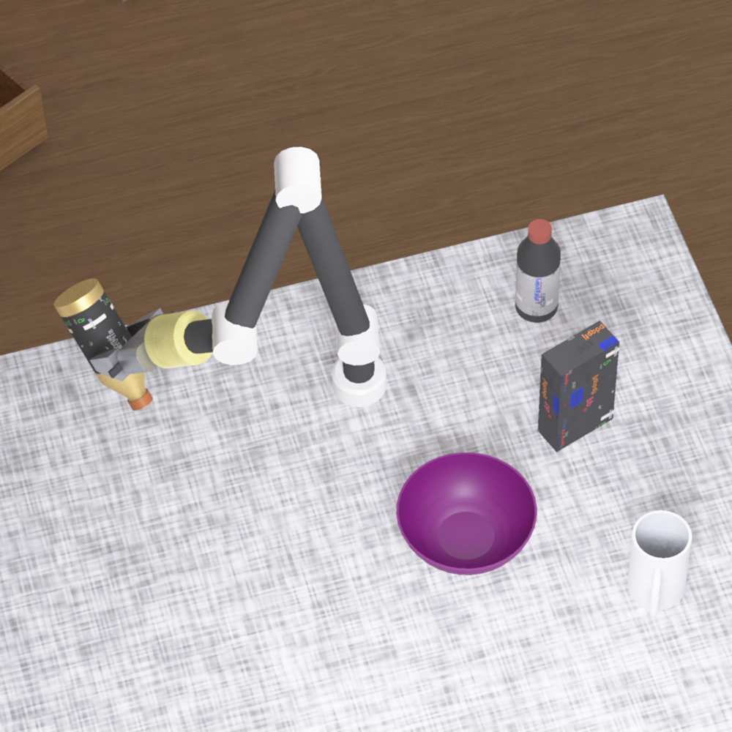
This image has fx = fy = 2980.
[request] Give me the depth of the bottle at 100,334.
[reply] ~3.68 m
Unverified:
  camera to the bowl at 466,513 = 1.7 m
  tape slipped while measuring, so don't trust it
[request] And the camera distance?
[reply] ~3.7 m
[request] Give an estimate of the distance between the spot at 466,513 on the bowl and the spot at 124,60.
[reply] ~1.82 m
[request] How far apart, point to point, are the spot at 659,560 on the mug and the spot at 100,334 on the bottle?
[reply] ~0.74 m
